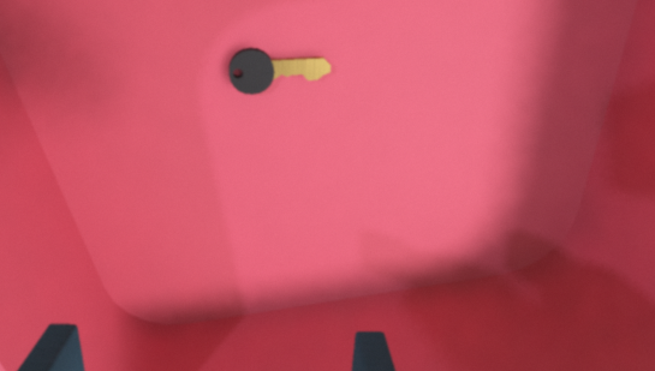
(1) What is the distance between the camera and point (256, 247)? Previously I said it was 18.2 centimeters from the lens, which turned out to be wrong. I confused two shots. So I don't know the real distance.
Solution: approx. 24.5 centimeters
